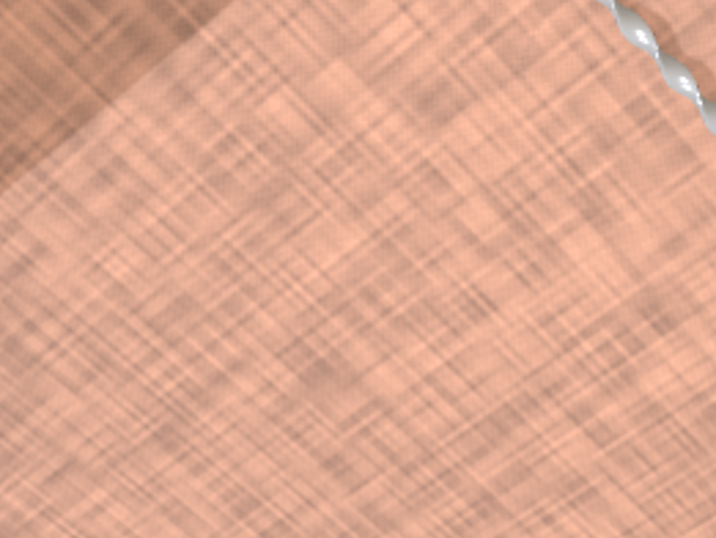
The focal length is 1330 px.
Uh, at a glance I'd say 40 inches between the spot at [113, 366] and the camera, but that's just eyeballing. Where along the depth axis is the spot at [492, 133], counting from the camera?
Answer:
7.1 inches
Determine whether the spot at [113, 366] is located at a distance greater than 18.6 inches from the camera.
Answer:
no
